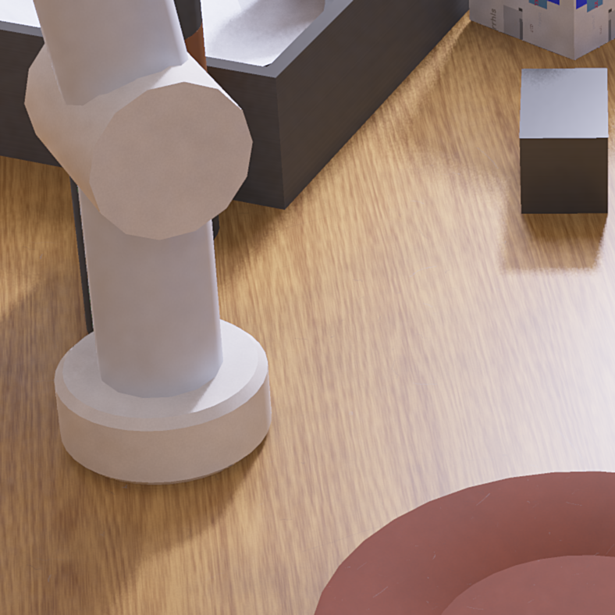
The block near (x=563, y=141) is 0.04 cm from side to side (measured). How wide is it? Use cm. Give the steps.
0.04 cm can't be right, so I'll go by the picture.
Distance from the camera ≈ 148.1 cm
Opposite edges: (519, 141), (607, 140)
Size in pixels = sqrt((607 - 519)^2 + (141 - 140)^2) = 88 px
Focal length ≈ 3000 px
Real size = distance from the camera * size in pixels / focal length = 148.1 * 88 / 3000 = 4.3 cm
